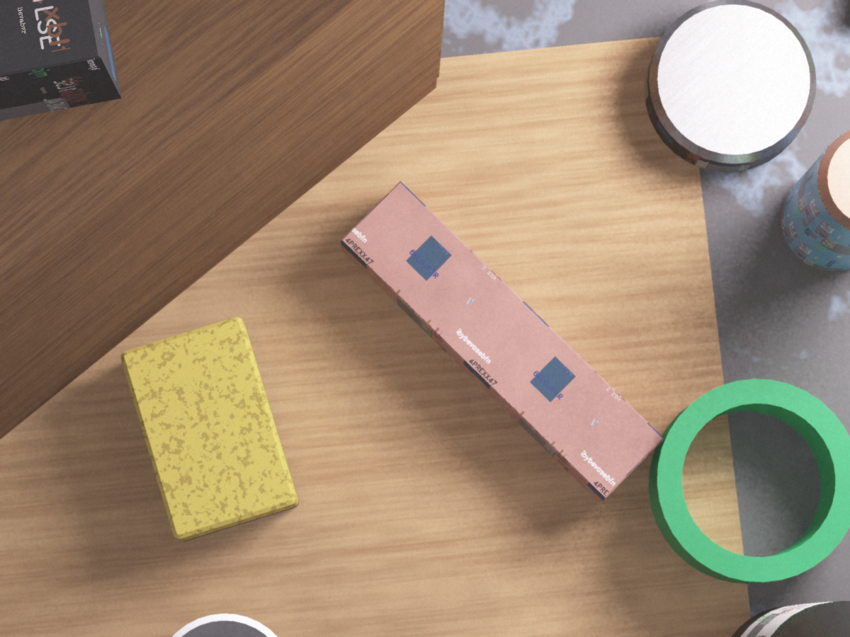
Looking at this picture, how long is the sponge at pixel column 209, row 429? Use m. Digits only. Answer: 0.1
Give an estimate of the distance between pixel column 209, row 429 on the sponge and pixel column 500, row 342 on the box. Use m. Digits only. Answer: 0.15
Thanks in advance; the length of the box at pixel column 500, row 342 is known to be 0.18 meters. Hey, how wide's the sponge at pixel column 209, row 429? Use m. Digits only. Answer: 0.06
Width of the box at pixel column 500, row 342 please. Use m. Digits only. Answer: 0.04
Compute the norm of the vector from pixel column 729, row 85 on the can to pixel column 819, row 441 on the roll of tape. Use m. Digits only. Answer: 0.18
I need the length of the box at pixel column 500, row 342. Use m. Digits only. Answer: 0.18
